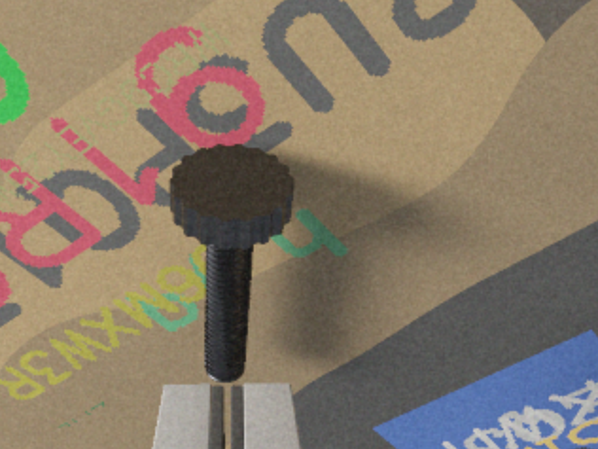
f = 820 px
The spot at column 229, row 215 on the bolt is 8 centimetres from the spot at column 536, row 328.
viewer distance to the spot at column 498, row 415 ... 18.9 centimetres.
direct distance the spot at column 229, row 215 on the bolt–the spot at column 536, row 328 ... 8 centimetres.
